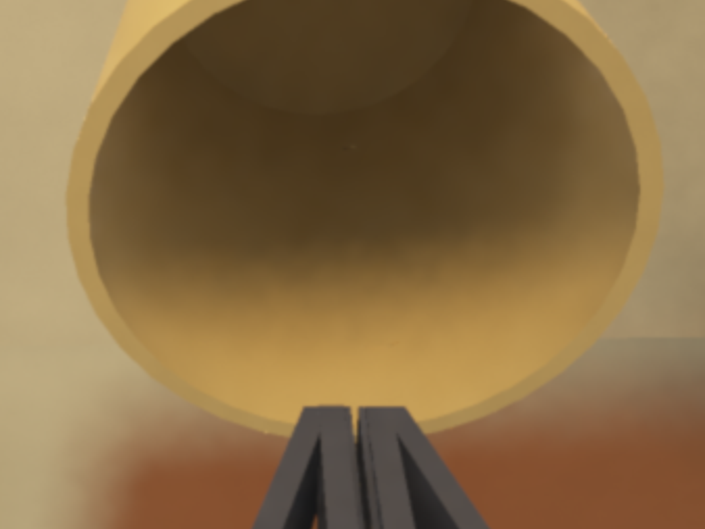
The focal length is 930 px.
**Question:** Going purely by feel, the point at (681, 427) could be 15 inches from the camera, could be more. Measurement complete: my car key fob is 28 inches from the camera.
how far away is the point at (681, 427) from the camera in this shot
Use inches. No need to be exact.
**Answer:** Approximately 13 inches.

